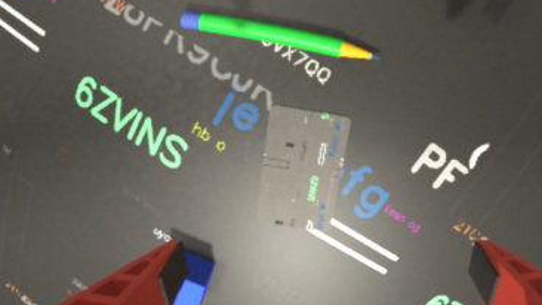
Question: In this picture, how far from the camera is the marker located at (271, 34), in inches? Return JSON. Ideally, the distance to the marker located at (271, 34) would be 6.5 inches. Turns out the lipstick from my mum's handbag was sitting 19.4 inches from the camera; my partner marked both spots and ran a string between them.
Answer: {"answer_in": 8.7}

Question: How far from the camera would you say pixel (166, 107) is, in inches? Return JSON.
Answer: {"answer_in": 10.1}

